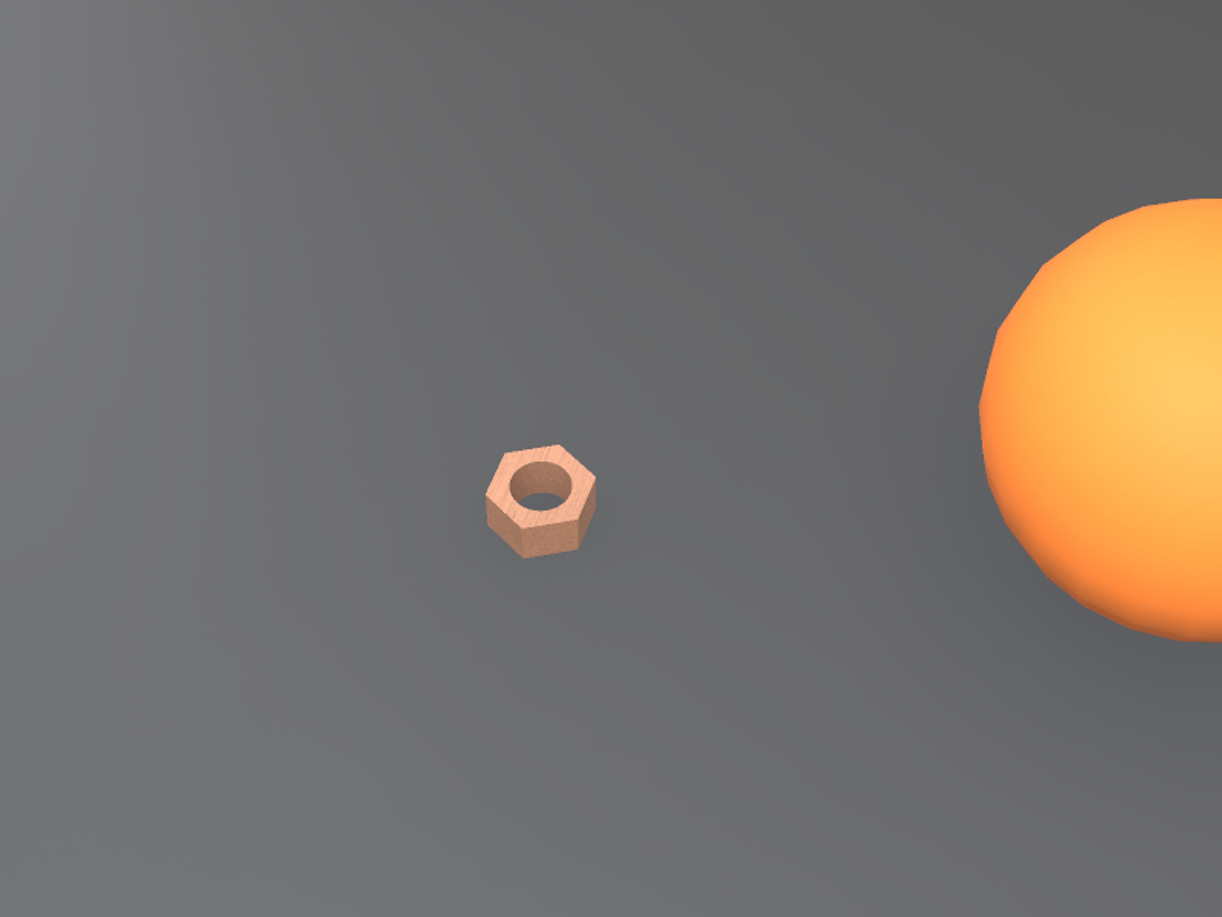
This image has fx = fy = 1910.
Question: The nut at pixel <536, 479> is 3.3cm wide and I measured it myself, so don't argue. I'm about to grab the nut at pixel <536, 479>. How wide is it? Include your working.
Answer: Physical span ≈ 3.3 cm (your figure)
So the width is 3.3 cm.
